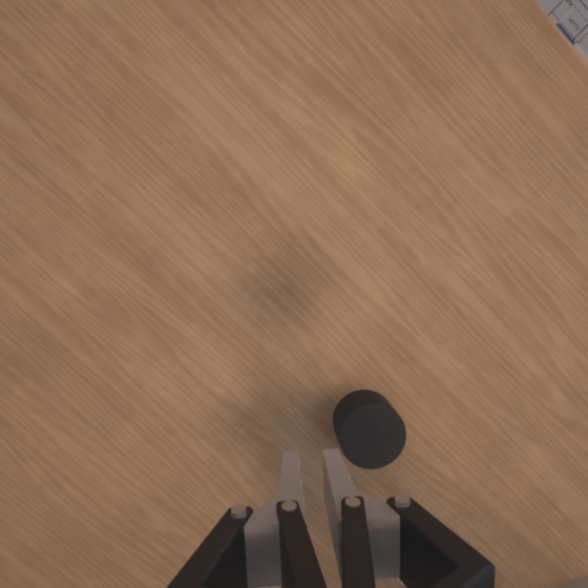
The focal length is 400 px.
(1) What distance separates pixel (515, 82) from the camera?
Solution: 0.276m
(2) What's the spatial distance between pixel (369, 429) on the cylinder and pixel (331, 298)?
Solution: 0.092m
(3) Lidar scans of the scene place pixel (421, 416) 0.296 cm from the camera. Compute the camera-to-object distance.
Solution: That 0.296 cm doesn't fit this picture. I'd estimate 0.296m.
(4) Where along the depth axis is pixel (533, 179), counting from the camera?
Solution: 0.284m
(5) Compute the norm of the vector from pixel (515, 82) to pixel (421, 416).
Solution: 0.246m
